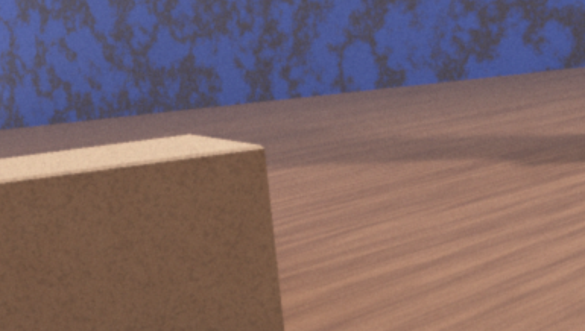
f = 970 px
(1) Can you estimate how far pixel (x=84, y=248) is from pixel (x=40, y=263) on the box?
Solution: 11 millimeters or so.
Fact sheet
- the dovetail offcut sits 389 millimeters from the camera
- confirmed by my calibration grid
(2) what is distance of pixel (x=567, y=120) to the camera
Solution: Roughly 848 millimeters.
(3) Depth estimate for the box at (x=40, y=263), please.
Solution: 218 millimeters or so.
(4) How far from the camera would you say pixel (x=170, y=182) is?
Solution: I'd estimate 225 millimeters.
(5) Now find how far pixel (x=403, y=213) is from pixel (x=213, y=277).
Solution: I'd say 199 millimeters.
